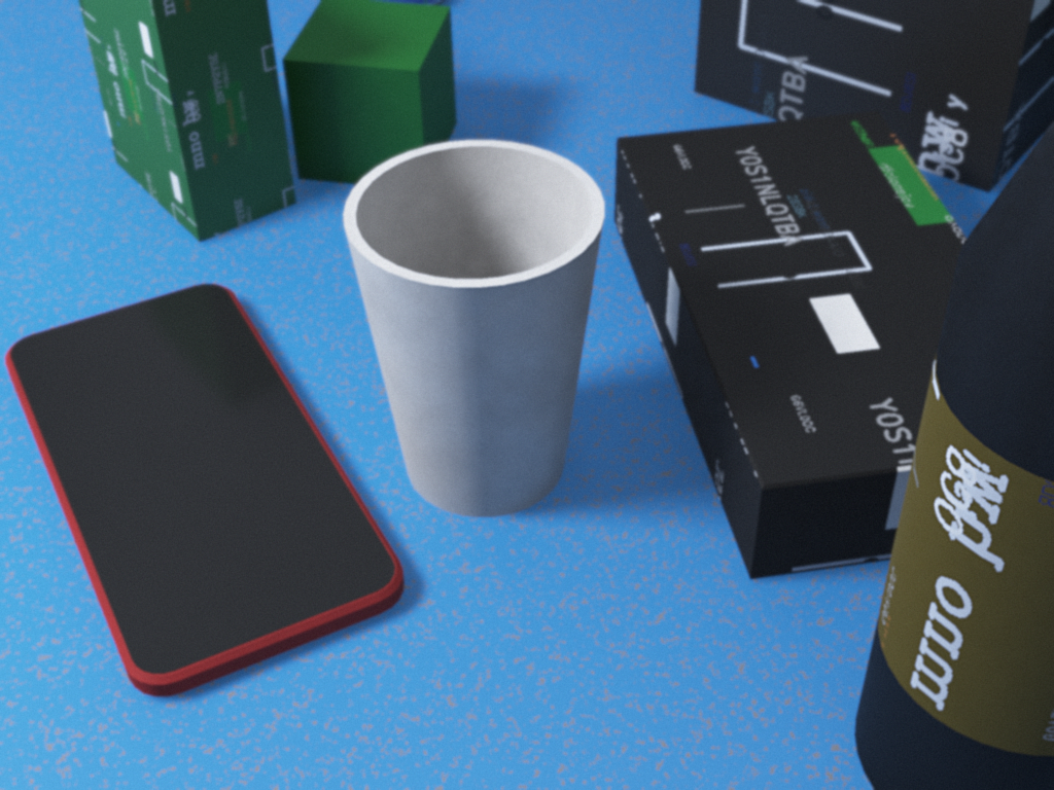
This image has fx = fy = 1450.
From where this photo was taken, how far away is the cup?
35.5 cm
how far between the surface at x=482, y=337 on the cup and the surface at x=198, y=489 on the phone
10.4 cm
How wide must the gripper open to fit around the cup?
5.7 cm
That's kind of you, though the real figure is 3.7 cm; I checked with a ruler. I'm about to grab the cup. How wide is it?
3.7 cm
